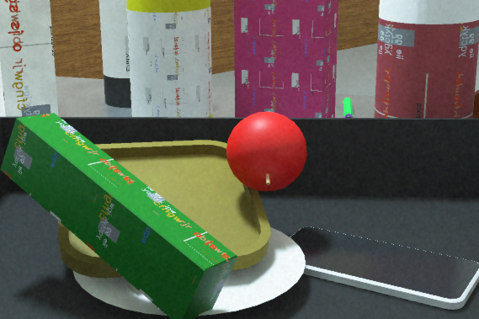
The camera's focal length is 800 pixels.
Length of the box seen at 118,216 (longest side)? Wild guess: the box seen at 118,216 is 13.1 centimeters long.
17.7 centimeters.
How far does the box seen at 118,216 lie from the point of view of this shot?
Maybe 49.7 centimeters.
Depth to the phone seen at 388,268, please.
The phone seen at 388,268 sits about 56.4 centimeters away.
